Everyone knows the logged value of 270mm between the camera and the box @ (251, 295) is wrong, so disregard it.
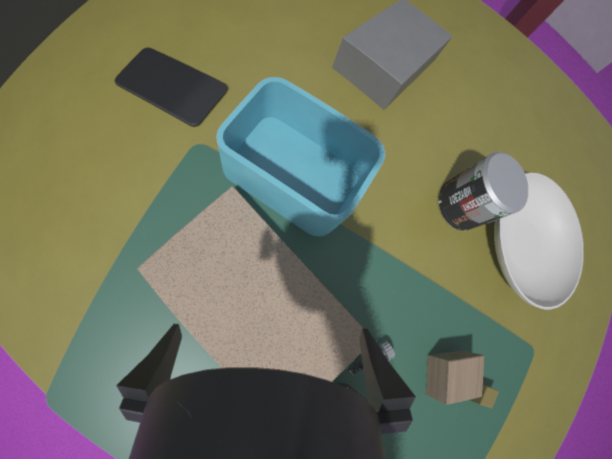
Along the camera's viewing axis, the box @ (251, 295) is 345mm out.
